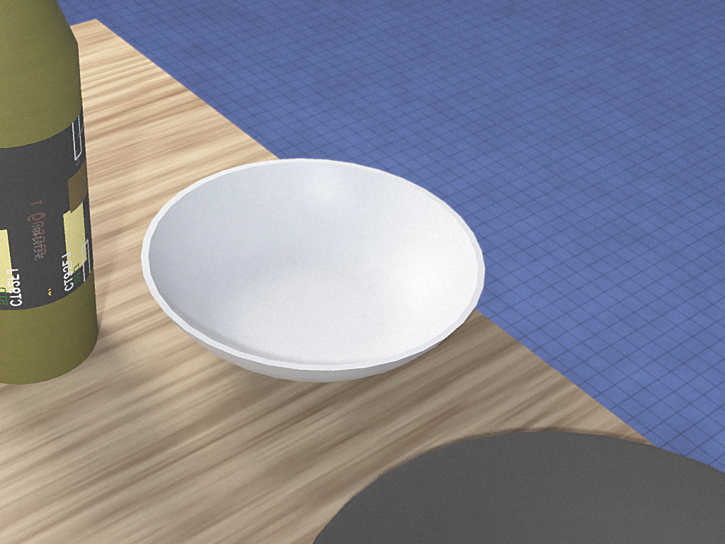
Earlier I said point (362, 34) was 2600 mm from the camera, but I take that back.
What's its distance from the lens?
2475 mm
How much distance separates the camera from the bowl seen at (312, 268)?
586 mm
